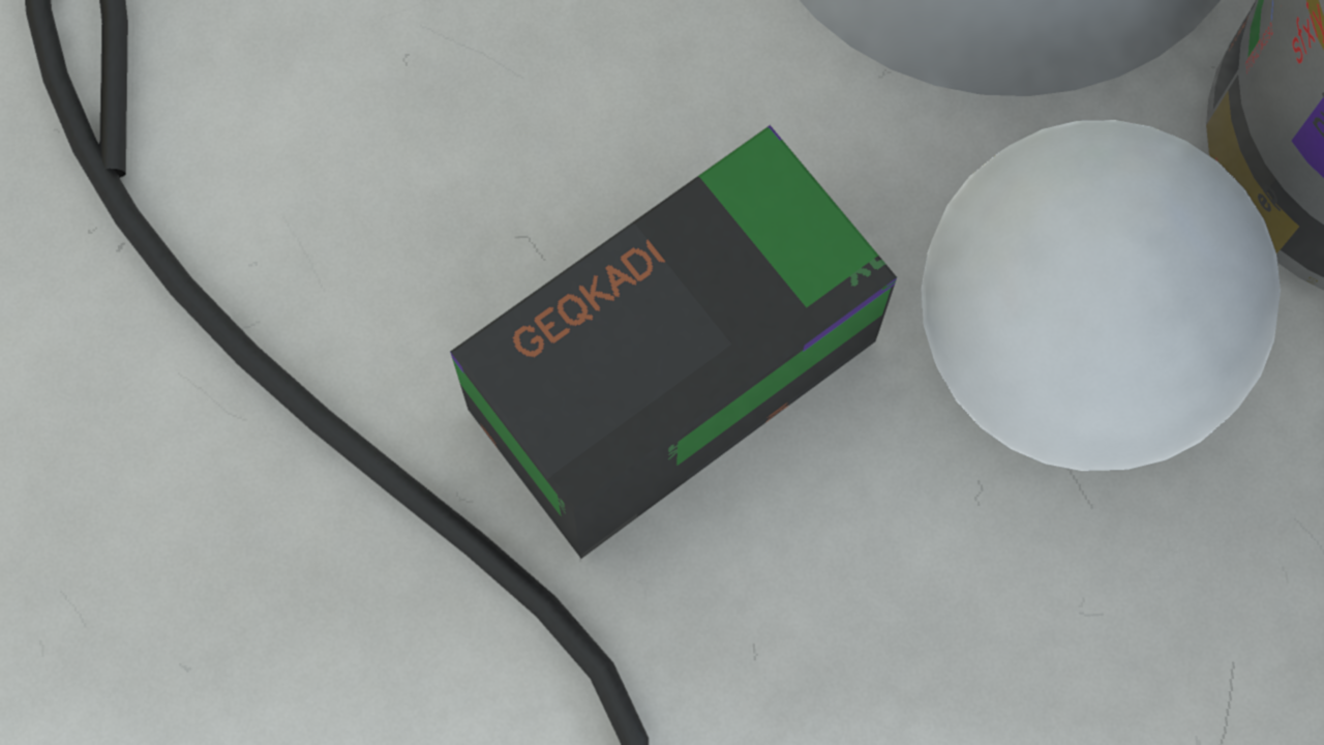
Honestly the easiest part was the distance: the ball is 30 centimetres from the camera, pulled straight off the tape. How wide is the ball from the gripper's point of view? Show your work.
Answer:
Depth: about 30.0 cm (given)
Edge pixels: (936, 230), (1265, 362)
Size in pixels = sqrt((1265 - 936)^2 + (362 - 230)^2) = 354 px
Focal length: about 2140 px
Physical size = depth * size in pixels / focal length = 30.0 * 354 / 2140 = 5.0 cm
